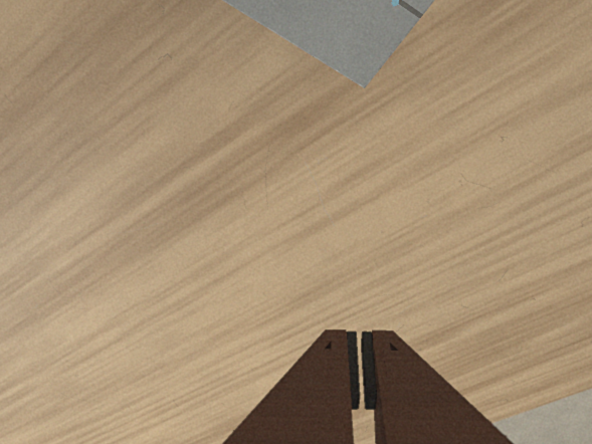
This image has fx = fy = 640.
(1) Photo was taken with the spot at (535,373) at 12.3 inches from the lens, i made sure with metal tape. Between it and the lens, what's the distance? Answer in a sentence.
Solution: The distance from the camera to the spot at (535,373) is 12.3 inches.
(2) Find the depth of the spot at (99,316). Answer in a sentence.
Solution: The depth of the spot at (99,316) is 11.8 inches.
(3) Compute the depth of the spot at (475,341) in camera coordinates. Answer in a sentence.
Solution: The depth of the spot at (475,341) is 11.8 inches.
